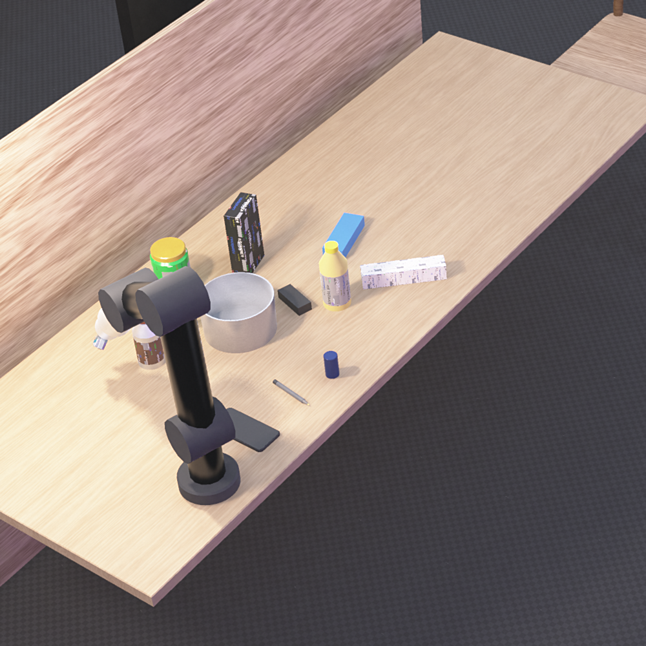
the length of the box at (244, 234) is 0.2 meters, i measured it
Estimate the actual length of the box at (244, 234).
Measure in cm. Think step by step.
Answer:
Real span = 20.0 cm (as stated)
There's nothing to calculate: the length is 20.0 cm.
